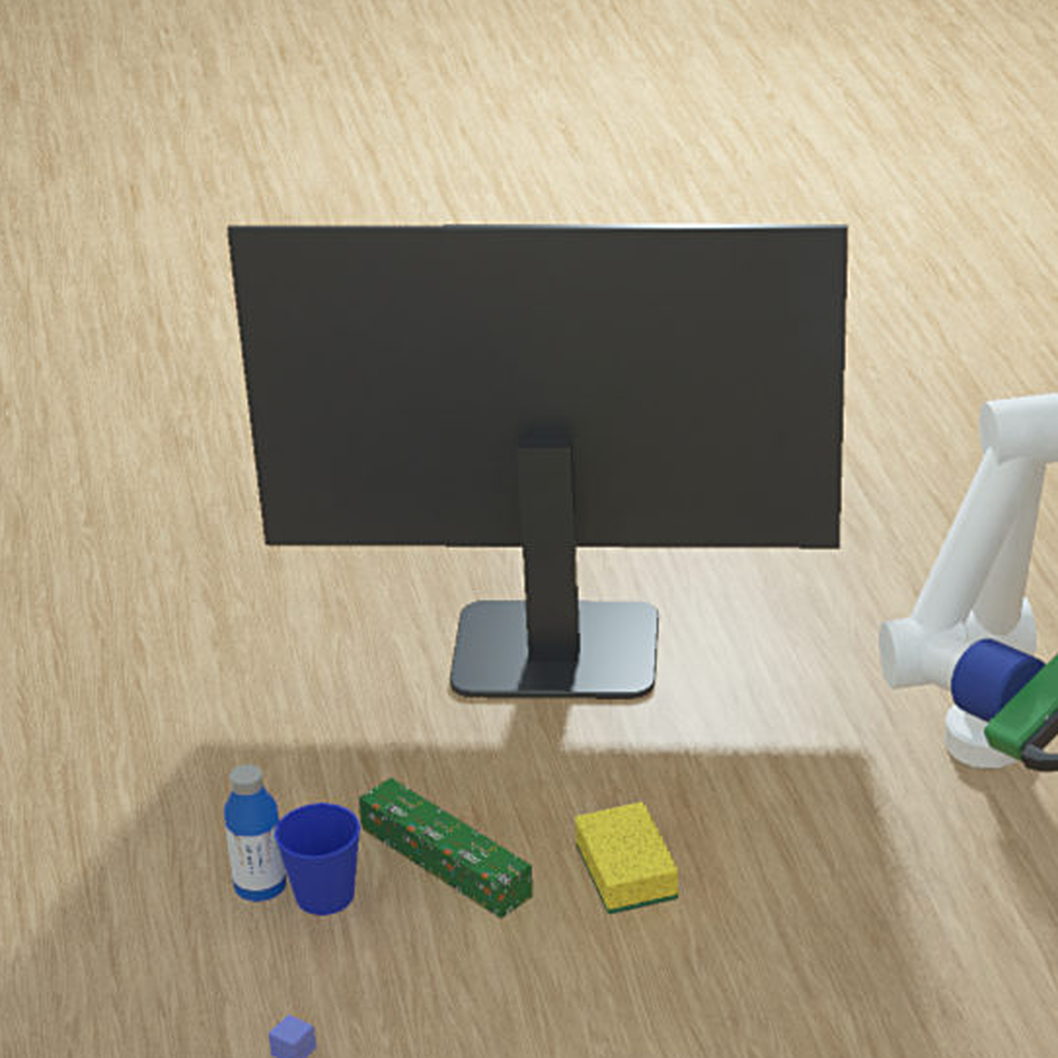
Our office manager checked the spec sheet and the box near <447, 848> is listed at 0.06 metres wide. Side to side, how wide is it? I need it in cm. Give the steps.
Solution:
True size ~ 6.0 cm (given)
Answer: 6.0 cm
